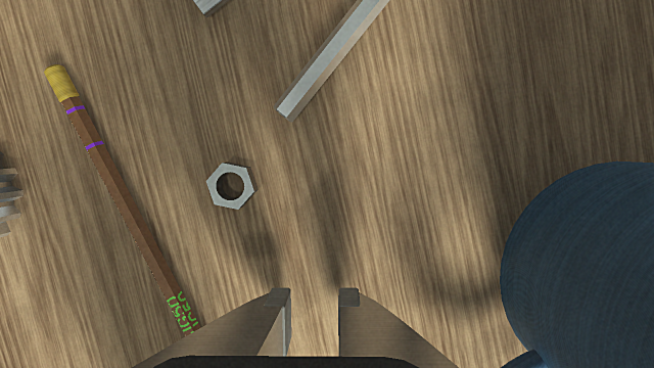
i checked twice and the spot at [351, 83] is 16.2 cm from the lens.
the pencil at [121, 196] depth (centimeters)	16.1
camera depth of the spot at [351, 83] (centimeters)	16.2
